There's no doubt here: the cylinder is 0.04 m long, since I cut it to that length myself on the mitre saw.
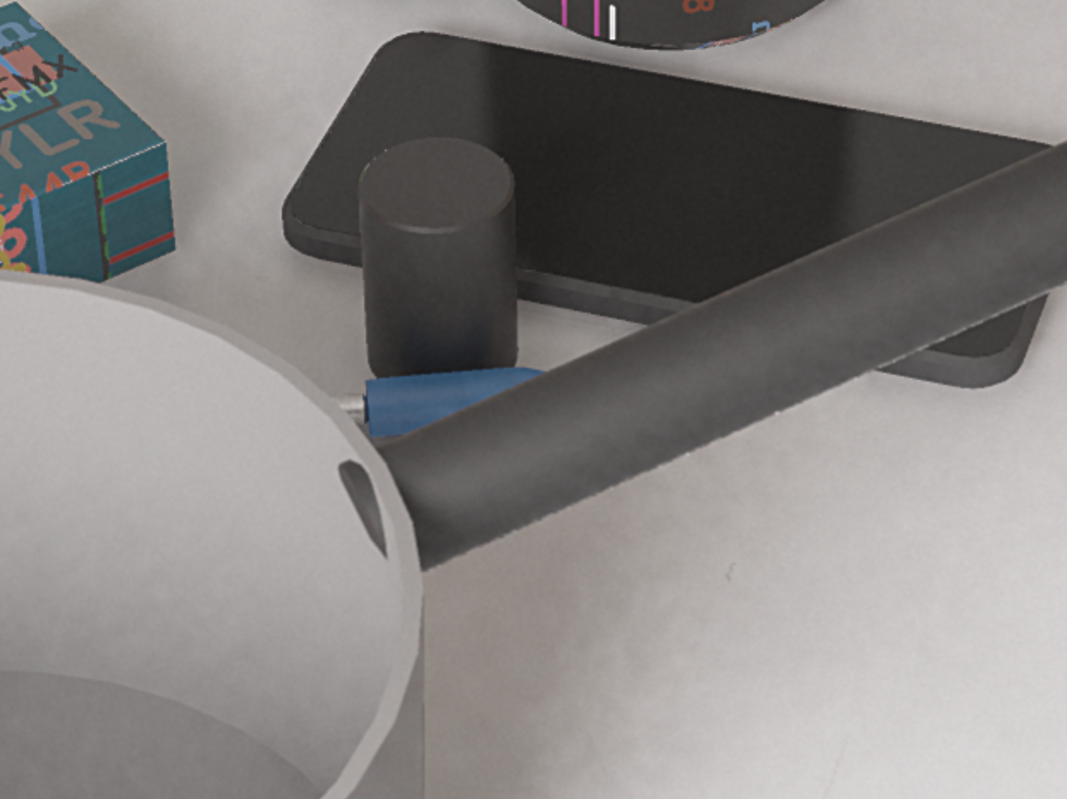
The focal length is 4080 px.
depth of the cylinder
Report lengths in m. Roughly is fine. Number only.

0.68

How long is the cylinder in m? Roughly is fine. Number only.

0.04

